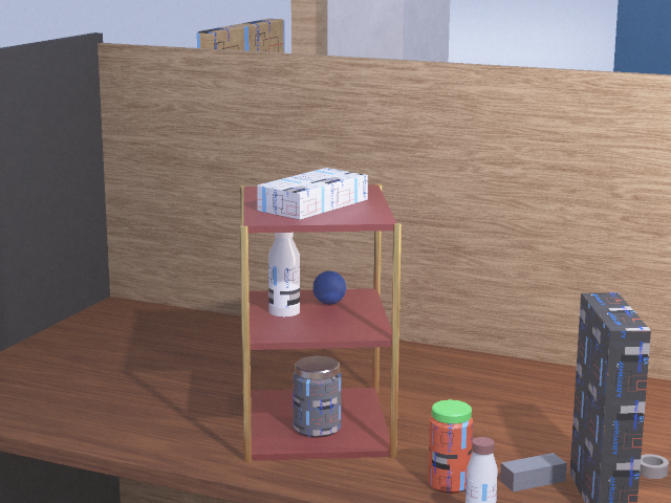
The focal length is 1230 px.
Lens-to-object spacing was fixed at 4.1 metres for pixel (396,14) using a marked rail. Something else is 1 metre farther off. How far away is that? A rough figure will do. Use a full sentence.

That would be 5.1 metres.

